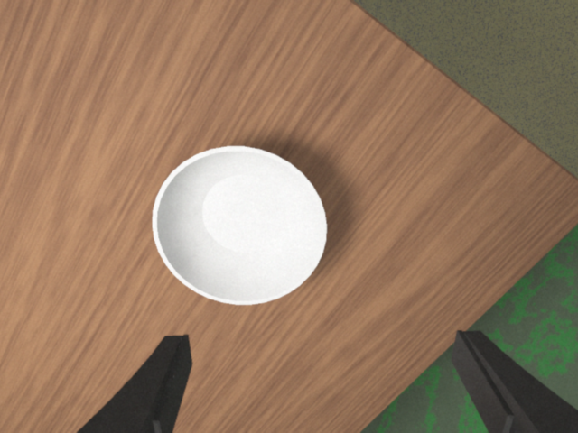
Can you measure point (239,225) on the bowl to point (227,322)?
roughly 104 mm
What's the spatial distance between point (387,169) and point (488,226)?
roughly 104 mm
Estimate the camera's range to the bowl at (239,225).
roughly 330 mm
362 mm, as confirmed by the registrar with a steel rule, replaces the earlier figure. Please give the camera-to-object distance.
362 mm
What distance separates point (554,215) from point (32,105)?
roughly 468 mm
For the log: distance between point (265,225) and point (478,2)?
roughly 957 mm
